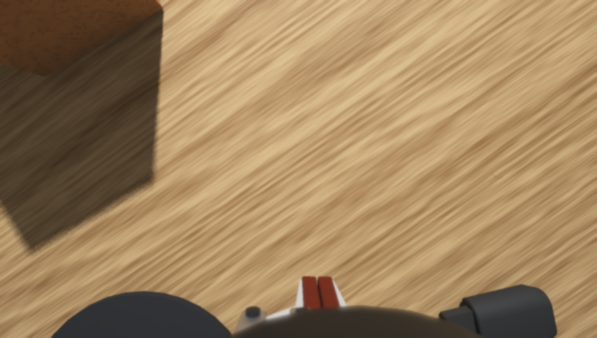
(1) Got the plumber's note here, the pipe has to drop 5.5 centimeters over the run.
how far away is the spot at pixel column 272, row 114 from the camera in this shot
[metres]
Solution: 0.152 m
